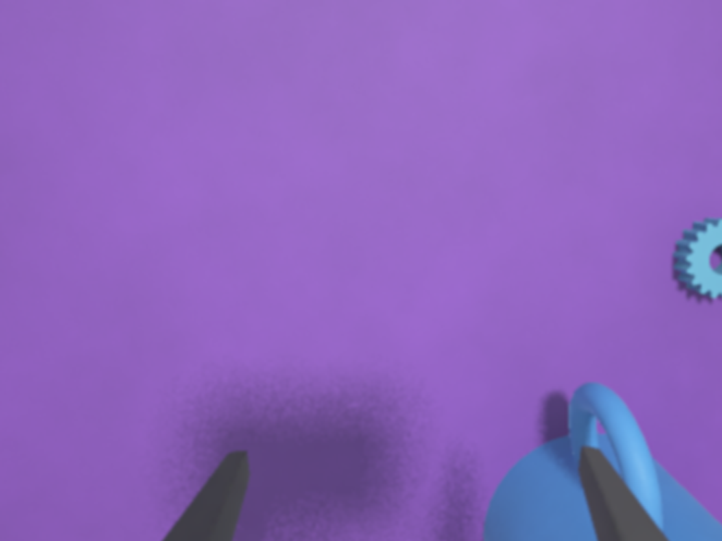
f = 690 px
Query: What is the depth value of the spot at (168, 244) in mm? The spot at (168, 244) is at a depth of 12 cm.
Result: 120 mm
